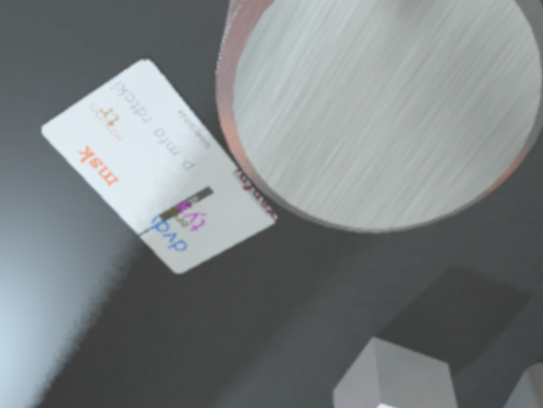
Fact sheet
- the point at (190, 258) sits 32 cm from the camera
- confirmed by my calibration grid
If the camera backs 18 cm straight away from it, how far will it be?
50 cm
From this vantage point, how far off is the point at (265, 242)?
31.5 cm
